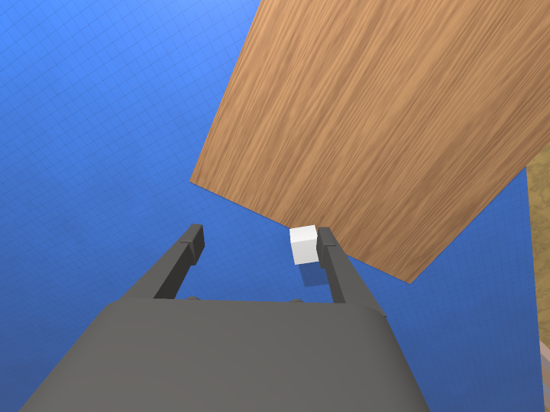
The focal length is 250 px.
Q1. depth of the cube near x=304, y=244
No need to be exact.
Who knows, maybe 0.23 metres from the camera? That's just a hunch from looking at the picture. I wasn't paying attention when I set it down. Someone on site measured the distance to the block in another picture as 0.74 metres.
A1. About 0.27 metres

